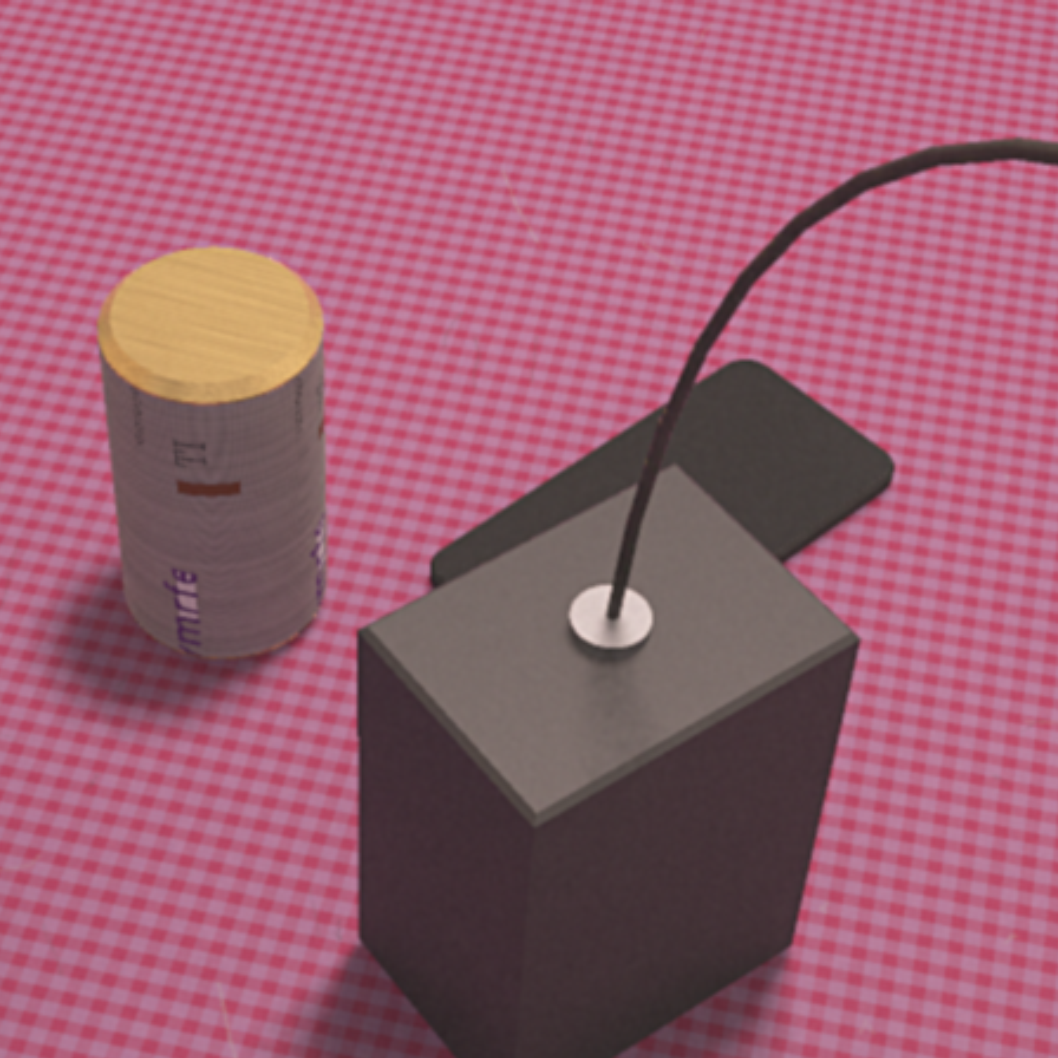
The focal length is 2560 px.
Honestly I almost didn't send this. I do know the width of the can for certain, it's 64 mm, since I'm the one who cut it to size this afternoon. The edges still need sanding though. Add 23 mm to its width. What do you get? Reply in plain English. That comes to 87 mm.
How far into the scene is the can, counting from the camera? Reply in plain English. 747 mm.
